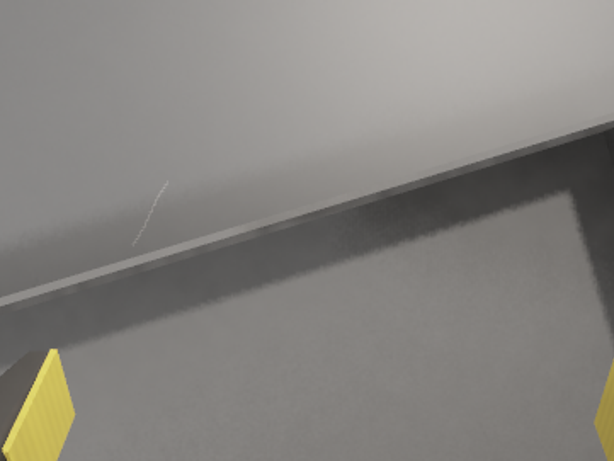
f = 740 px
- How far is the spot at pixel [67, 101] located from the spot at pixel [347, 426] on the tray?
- Roughly 133 millimetres
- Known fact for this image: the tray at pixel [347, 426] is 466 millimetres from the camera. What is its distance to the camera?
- 466 millimetres
